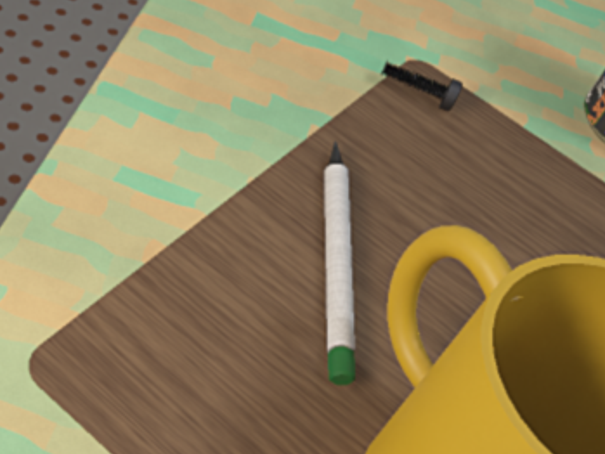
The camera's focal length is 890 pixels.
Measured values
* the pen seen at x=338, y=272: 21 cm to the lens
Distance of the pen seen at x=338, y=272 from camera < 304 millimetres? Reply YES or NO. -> YES
